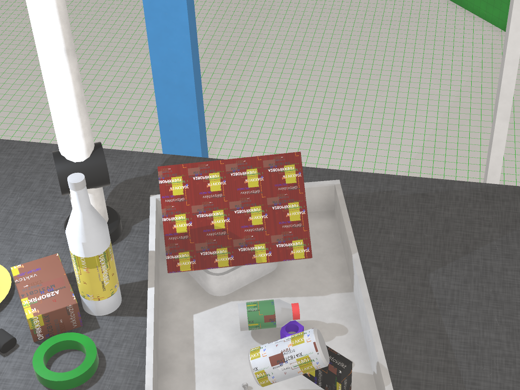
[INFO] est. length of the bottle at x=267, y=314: 0.11 m
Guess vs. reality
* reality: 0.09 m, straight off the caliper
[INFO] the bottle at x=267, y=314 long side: 0.09 m
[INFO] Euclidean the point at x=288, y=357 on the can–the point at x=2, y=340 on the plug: 0.45 m
